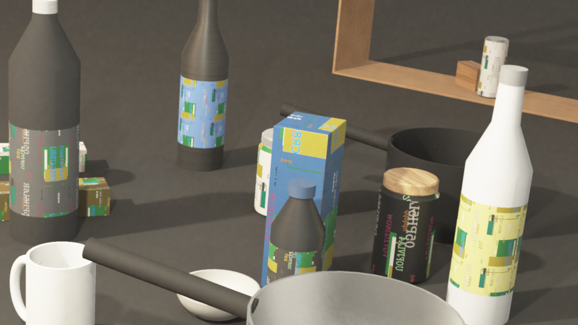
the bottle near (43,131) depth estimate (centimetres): 122.1
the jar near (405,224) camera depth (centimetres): 121.3
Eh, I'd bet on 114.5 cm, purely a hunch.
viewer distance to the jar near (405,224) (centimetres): 121.3
